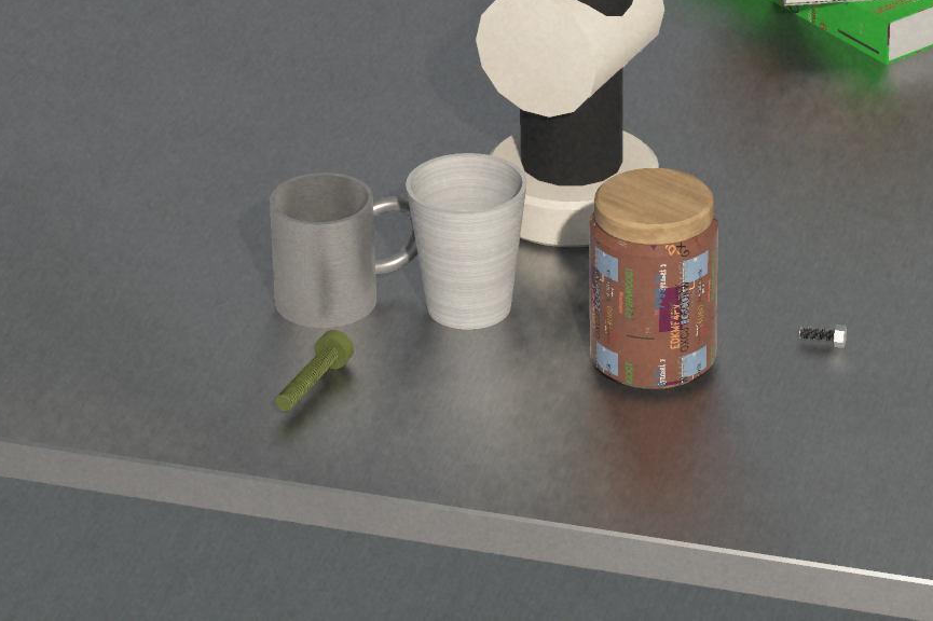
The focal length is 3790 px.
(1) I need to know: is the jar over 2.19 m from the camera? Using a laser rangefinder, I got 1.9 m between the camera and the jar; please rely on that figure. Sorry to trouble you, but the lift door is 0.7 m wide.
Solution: no
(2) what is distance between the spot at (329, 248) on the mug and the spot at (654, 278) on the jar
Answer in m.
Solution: 0.18 m
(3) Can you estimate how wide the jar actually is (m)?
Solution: 0.06 m
